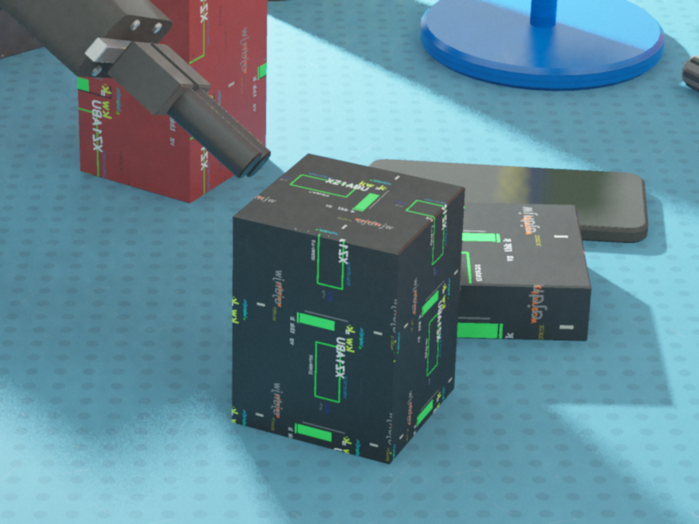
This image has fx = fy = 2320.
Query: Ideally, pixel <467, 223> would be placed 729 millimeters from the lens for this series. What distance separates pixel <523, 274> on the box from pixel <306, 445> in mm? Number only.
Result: 145
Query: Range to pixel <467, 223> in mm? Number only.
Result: 1094
